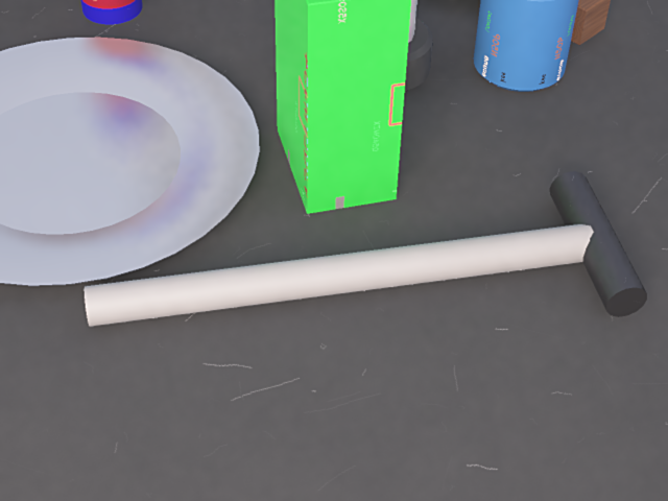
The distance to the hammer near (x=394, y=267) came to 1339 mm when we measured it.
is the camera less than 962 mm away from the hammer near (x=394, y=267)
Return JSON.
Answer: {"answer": false}
